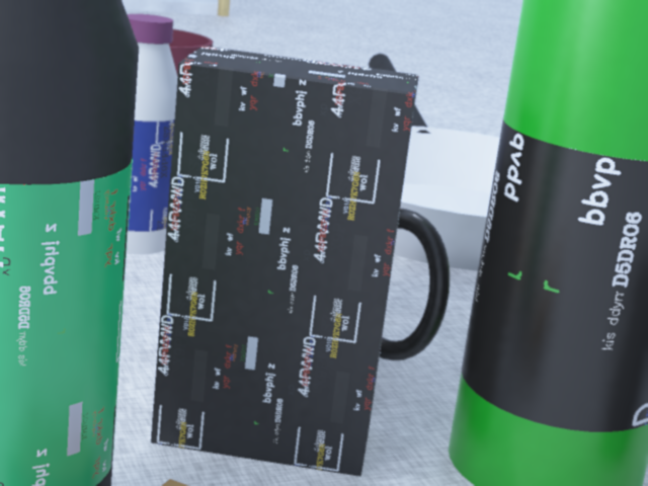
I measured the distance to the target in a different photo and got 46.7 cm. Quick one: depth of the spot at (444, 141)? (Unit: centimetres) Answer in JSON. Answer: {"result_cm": 95.9}
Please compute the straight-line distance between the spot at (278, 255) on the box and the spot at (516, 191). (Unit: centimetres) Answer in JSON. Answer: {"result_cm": 9.9}
